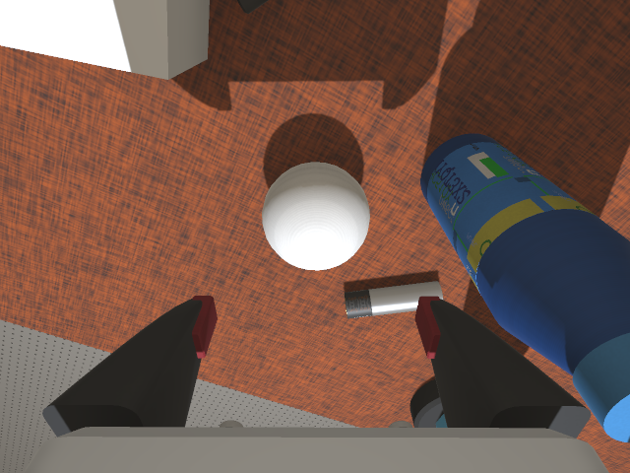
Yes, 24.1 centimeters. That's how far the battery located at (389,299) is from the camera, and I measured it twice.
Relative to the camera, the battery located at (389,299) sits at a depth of 24.1 centimeters.
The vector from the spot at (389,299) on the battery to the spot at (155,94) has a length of 18.3 centimeters.
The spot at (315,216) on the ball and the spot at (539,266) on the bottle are 8.8 centimeters apart.
